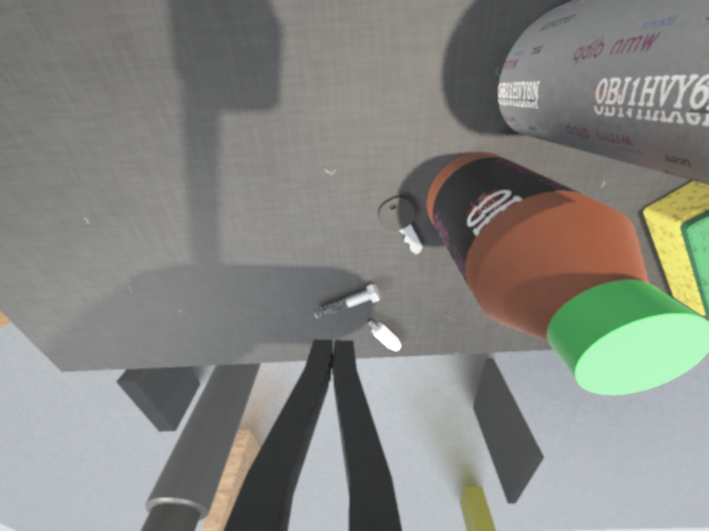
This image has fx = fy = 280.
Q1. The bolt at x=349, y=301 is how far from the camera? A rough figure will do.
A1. 0.2 metres

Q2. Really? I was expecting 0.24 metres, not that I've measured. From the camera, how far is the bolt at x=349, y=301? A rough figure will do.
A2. 0.2 metres

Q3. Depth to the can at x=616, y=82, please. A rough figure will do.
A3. 0.07 metres

